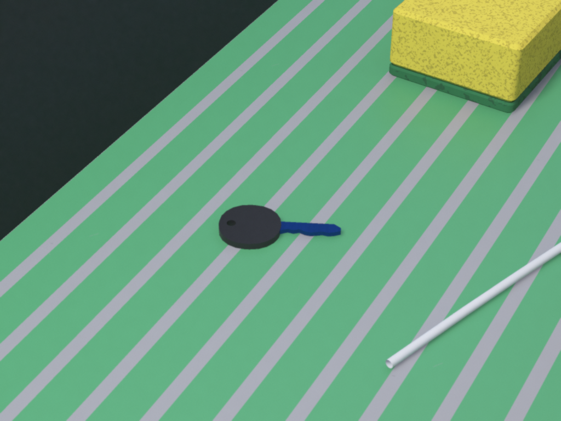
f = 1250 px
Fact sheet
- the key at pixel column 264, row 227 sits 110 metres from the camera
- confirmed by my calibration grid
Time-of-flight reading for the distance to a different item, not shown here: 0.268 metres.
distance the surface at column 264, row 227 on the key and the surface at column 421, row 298 0.077 metres.
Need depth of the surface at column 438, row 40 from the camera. 0.617 metres.
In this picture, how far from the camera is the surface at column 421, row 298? 0.51 metres.
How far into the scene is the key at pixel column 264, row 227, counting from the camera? 110 metres can't be right. It looks like about 0.541 metres.
